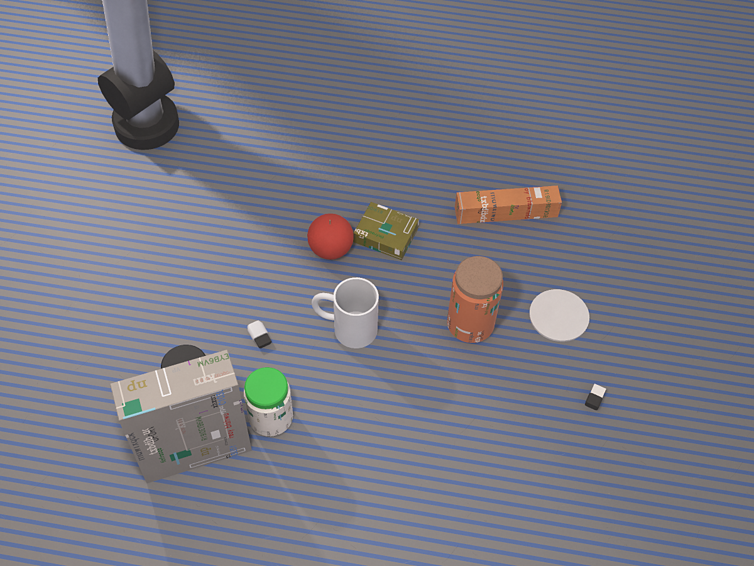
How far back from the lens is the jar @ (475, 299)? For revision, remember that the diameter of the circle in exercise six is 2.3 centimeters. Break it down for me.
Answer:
True size ≈ 7.4 cm
Edges: (450, 295), (499, 303)
Apparent size = √((499 - 450)² + (303 - 295)²) = 50 px
Focal length ≈ 1040 px
Distance = focal length · true size / apparent size = 1040 · 7.4 / 50 = 153.9 cm
